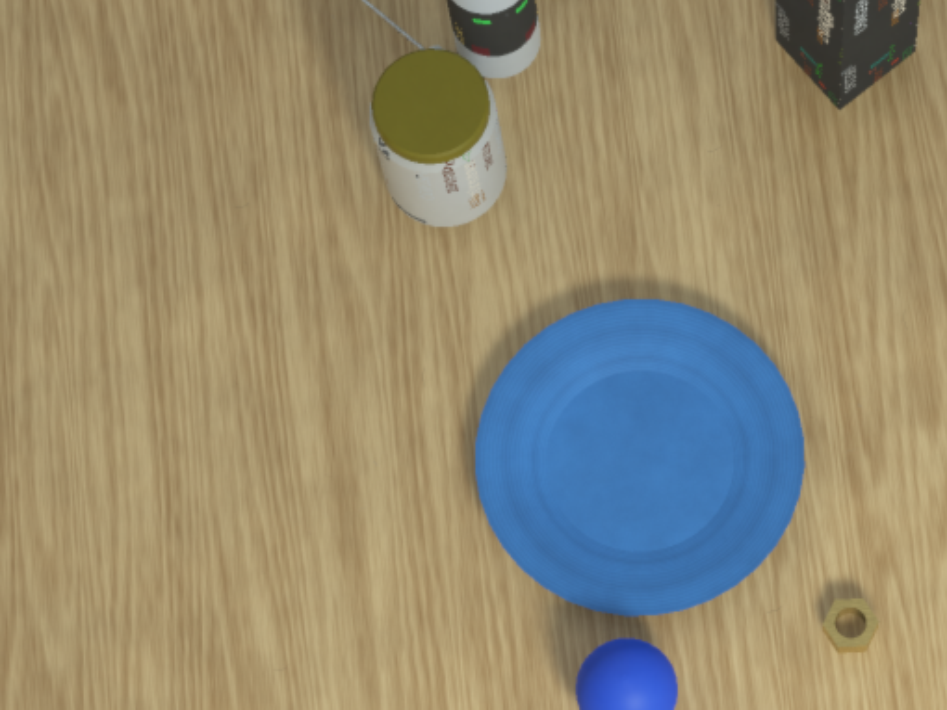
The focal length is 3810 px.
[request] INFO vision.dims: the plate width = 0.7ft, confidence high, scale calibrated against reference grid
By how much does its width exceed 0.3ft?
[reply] 0.4ft
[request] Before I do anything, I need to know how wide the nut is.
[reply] 0.1ft
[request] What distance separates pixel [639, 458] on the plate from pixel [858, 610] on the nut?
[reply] 0.6ft
